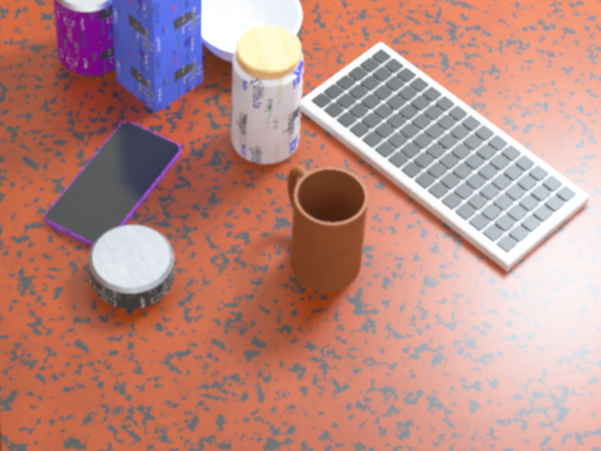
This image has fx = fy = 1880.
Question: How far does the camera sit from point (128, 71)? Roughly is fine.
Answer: About 2 m from the camera.

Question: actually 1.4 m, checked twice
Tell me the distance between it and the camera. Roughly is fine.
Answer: You said it's 1.4 m.

